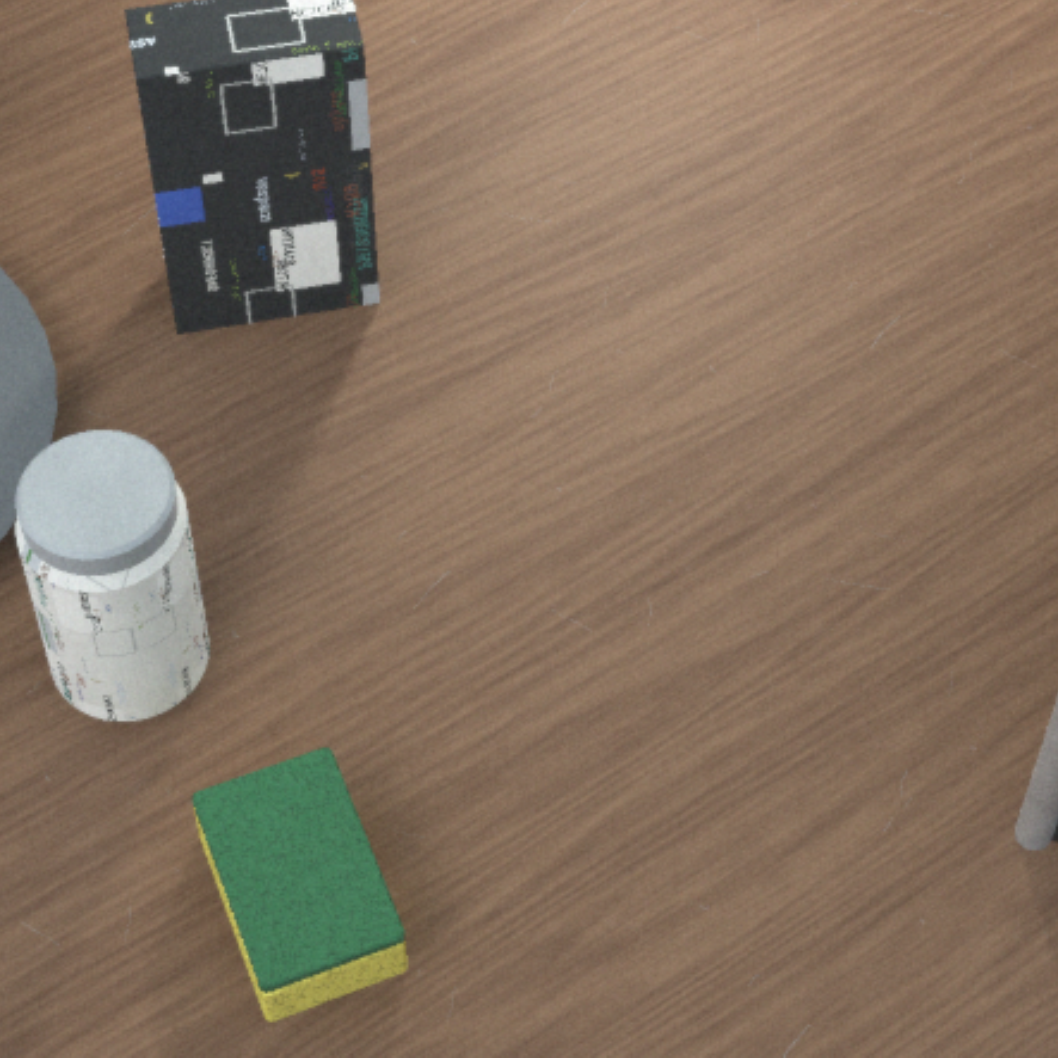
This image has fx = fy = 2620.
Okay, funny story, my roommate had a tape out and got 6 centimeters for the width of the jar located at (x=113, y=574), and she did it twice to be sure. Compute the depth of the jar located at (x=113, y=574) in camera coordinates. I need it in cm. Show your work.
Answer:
Physical size = 6.0 cm (as stated)
Endpoints: (30, 589), (195, 561)
Apparent size = √((195 - 30)² + (589 - 561)²) = 167 px
Depth = focal length · physical size / apparent size = 2620 · 6.0 / 167 = 94.1 cm
